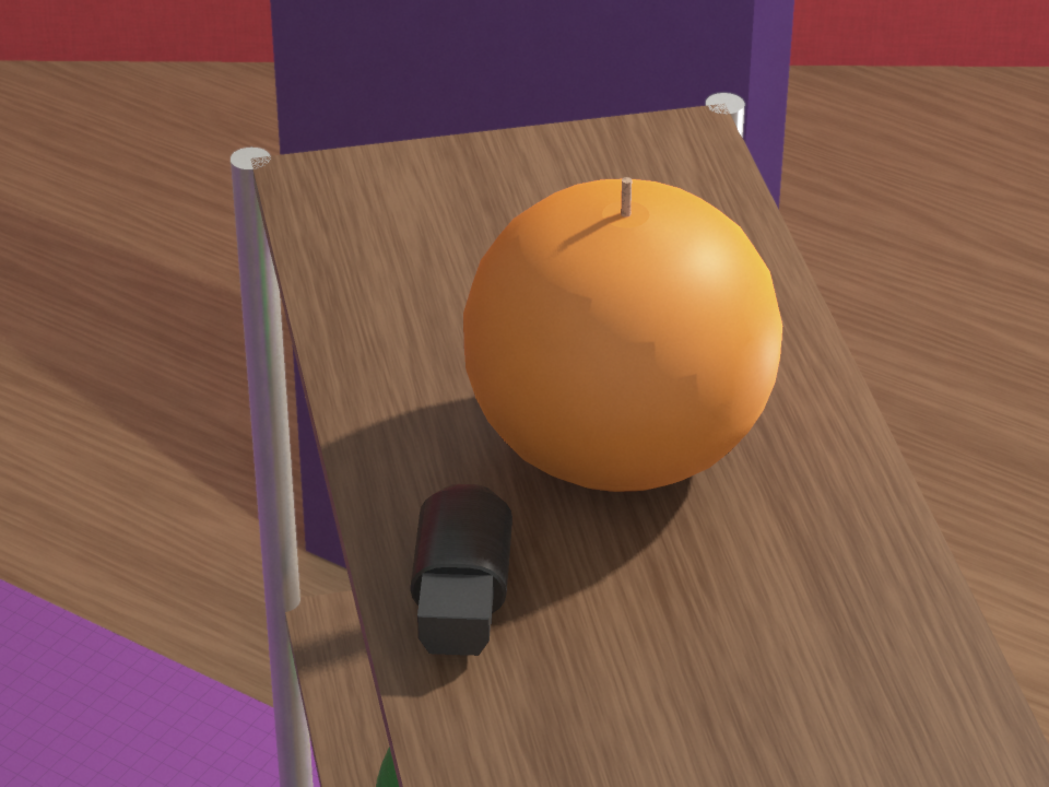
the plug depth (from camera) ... 25.7 in.
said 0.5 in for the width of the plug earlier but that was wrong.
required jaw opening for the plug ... 0.9 in.
